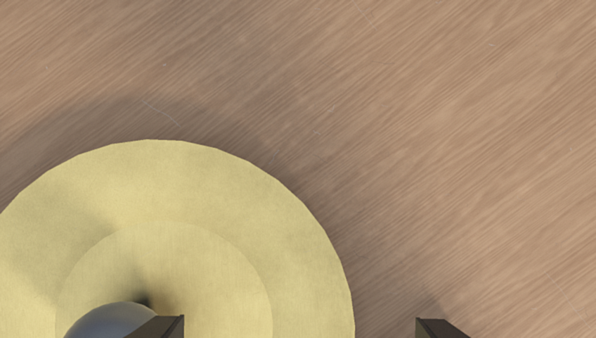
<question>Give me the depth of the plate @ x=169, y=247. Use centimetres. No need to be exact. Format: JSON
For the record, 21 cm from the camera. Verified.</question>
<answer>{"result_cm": 21}</answer>
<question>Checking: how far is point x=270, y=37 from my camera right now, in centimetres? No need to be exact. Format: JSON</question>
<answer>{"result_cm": 21}</answer>
